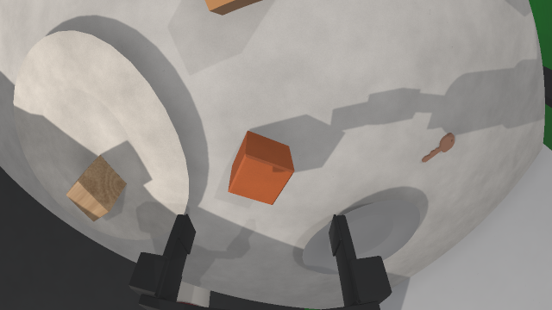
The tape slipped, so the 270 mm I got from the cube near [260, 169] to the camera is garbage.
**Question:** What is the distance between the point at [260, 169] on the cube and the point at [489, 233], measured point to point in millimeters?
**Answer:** 550 mm

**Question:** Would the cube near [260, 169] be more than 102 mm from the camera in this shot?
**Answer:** Yes

